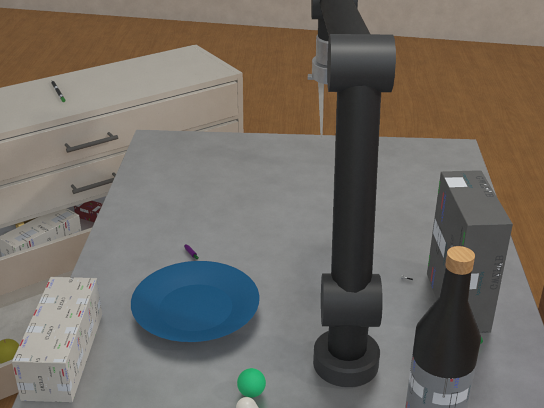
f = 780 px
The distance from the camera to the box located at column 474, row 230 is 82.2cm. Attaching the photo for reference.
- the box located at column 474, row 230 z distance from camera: 82.2cm
